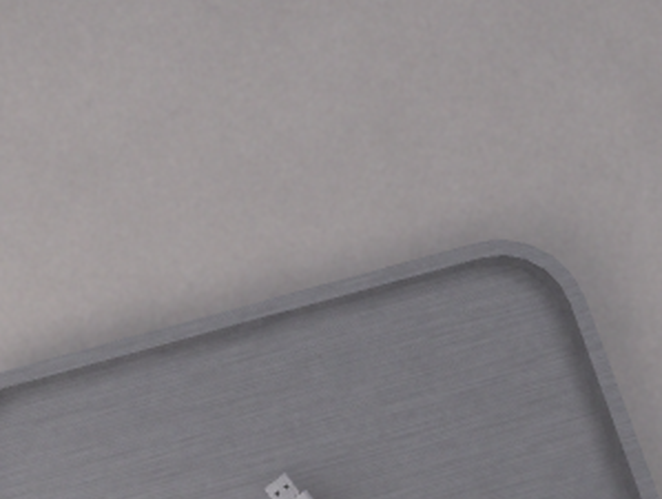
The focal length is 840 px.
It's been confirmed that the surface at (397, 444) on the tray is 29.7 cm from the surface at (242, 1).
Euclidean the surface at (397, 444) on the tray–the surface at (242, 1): 29.7 cm
